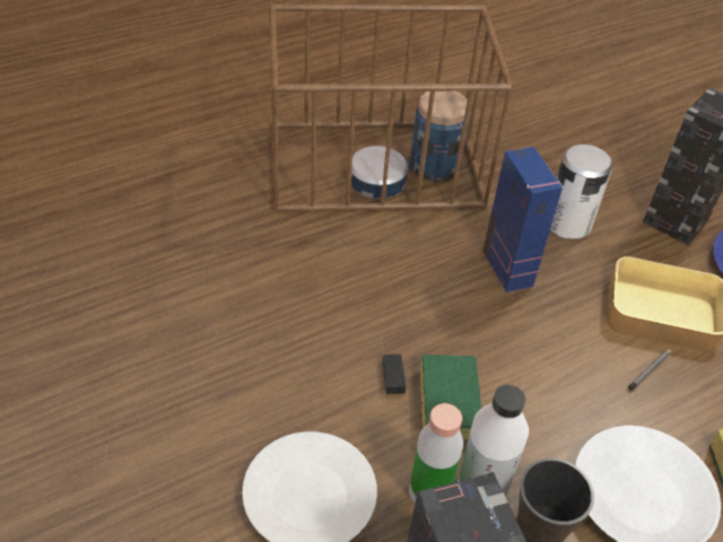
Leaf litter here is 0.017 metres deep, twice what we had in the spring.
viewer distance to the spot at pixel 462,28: 1.592 metres
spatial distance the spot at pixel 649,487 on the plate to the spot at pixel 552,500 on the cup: 0.117 metres
